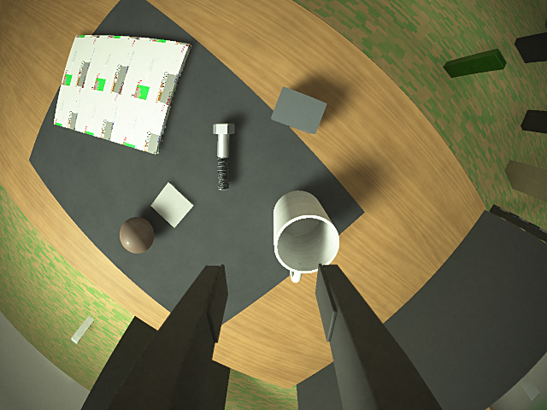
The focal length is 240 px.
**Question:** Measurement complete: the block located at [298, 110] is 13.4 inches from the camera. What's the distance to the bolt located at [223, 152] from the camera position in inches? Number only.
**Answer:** 15.8

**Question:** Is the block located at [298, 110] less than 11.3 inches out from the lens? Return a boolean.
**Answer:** false

